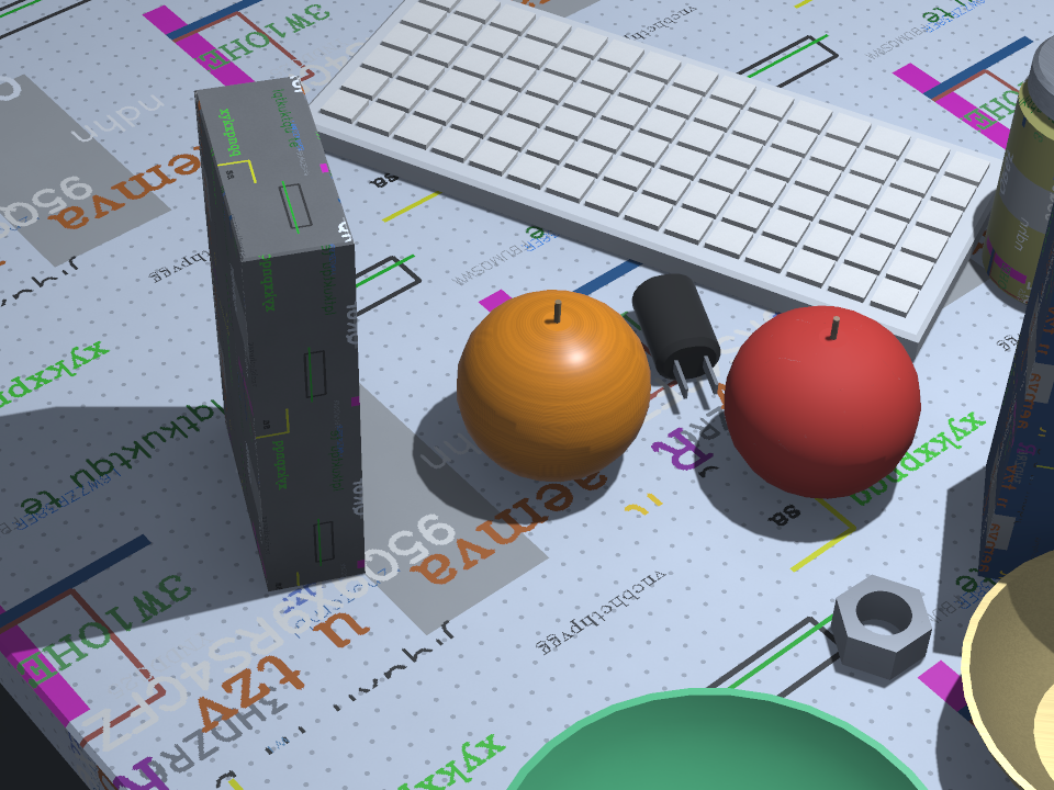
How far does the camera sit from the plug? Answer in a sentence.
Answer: I'd say 37.1 inches.
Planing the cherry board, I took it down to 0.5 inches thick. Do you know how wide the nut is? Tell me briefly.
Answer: Probably around 1.4 inches.
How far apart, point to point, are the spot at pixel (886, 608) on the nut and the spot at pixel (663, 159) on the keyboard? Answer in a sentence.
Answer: It's about 10.3 inches.
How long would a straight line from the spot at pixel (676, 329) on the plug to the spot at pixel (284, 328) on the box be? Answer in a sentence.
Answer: They're about 8.7 inches apart.
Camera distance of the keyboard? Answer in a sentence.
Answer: That's 40.6 inches.
